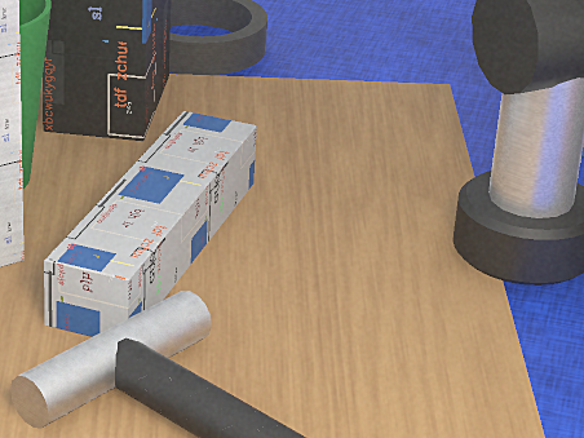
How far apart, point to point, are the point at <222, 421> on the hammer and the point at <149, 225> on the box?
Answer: Close to 0.151 m.
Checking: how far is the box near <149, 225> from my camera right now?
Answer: 0.891 m or so.
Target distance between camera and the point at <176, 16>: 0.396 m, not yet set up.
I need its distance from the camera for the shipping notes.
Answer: The camera is 1.227 m from the point at <176, 16>.
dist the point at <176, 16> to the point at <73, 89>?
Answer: The distance is about 0.196 m.
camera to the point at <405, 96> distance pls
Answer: Depth: 1.144 m.
